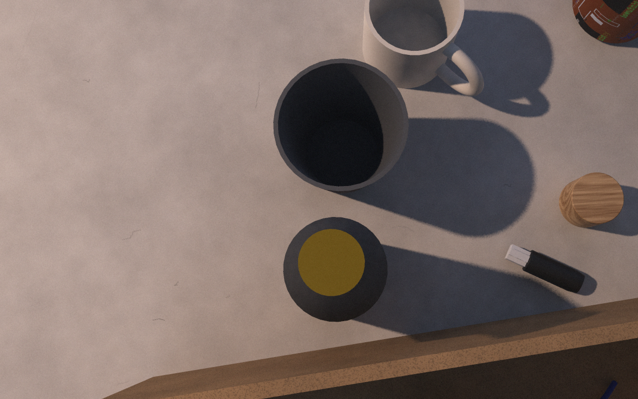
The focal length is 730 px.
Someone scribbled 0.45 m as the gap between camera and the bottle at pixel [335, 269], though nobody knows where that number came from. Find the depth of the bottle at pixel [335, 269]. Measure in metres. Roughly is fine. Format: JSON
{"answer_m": 0.33}

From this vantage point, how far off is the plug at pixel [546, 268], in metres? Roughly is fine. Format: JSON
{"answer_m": 0.54}

